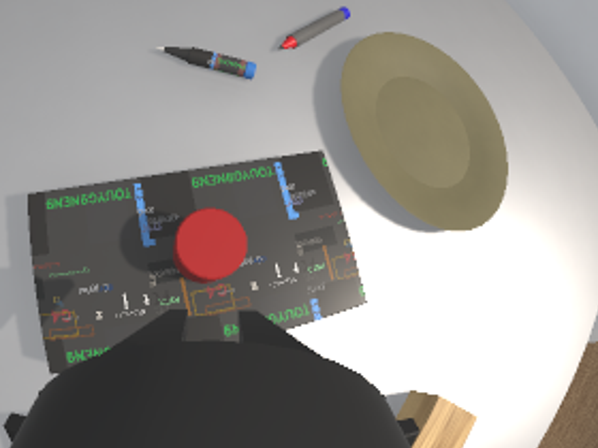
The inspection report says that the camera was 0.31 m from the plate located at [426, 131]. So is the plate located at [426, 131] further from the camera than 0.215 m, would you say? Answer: yes
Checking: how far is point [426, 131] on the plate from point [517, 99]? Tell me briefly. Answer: I get 0.209 m.
